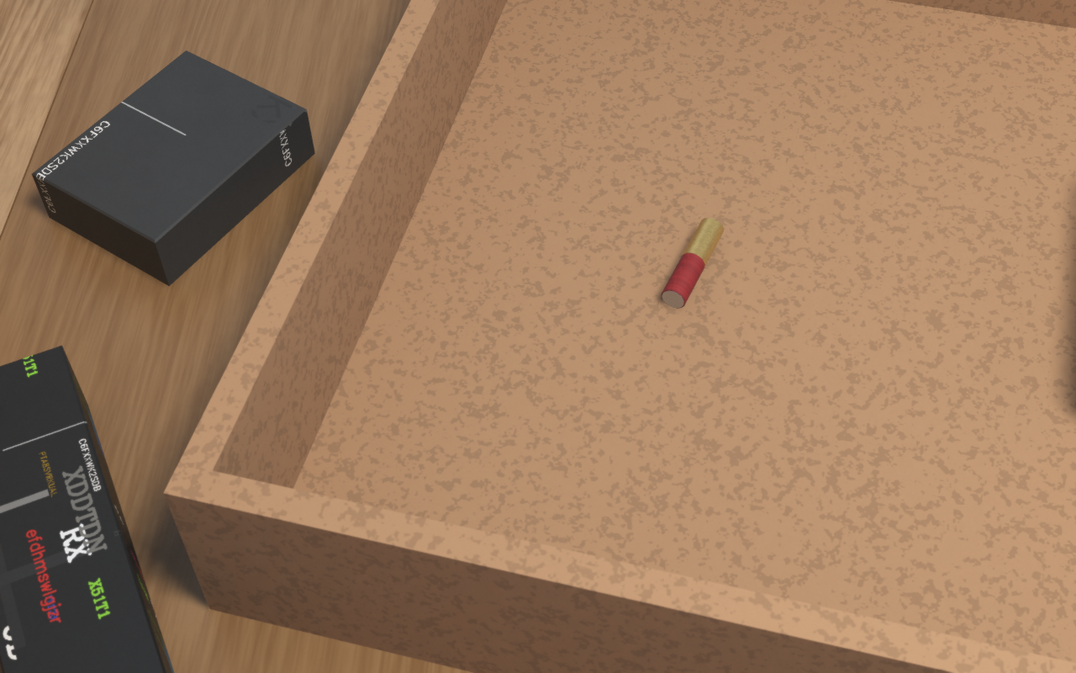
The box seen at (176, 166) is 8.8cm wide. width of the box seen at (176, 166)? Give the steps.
True size ≈ 8.8 cm, as given
Answer: 8.8 cm
